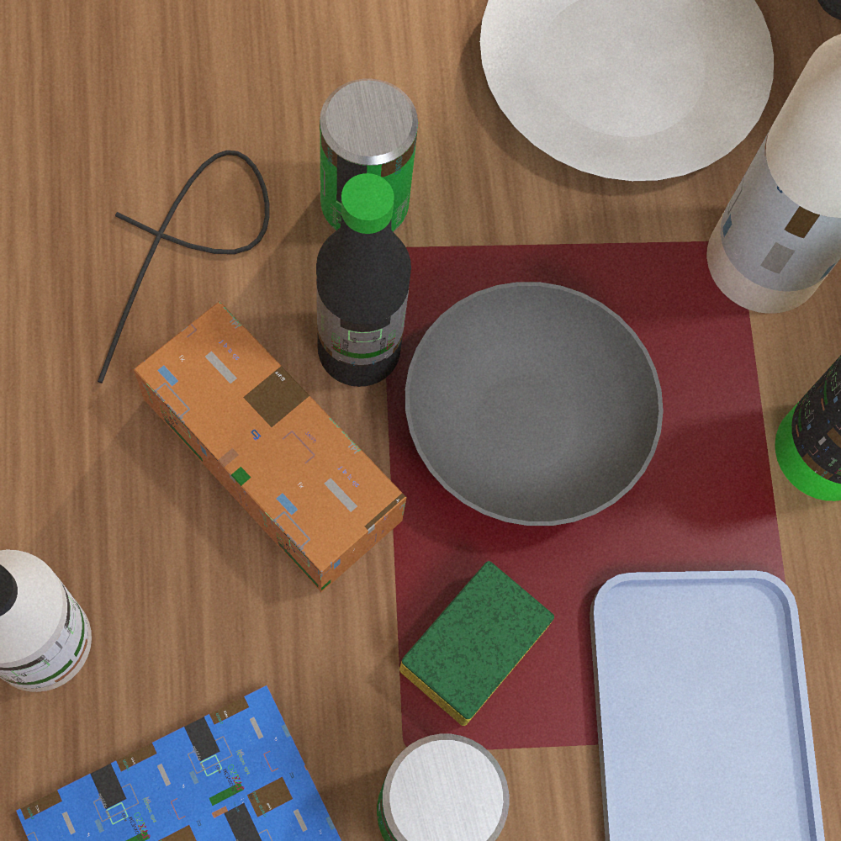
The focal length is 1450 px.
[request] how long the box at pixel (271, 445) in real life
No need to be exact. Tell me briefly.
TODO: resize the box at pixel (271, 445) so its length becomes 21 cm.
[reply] About 19 cm, I think.
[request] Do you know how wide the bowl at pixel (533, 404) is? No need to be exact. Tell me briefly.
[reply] roughly 18 cm
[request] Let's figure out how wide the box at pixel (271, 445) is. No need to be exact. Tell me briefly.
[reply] My estimate is 9 cm.
